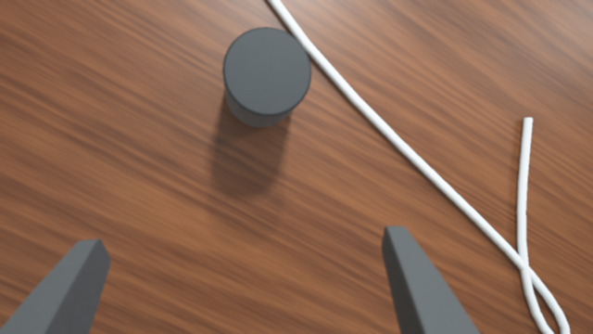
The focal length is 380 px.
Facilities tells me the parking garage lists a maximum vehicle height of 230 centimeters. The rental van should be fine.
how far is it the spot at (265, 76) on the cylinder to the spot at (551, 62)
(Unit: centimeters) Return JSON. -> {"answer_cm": 17.6}
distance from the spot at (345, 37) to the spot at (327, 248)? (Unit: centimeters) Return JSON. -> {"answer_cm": 11.1}
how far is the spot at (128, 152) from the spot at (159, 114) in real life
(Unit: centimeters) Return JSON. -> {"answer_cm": 2.4}
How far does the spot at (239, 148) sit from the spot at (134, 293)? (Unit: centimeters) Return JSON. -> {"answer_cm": 8.6}
